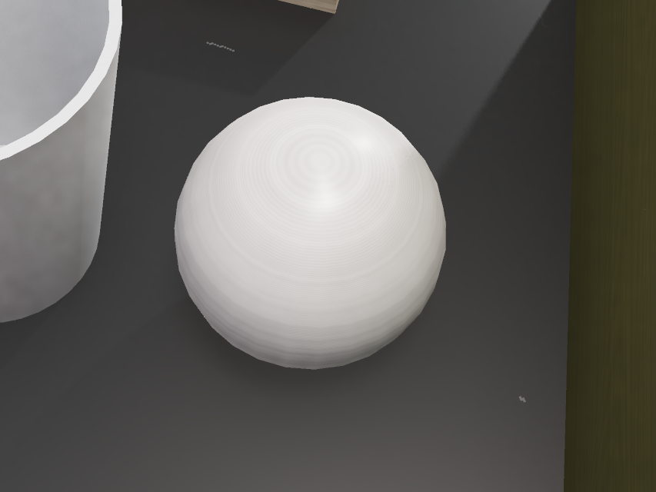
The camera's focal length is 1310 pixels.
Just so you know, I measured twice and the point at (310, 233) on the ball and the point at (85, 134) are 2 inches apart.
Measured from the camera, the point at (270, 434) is 13 inches away.
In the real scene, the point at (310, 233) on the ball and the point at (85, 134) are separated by 2 inches, point to point.
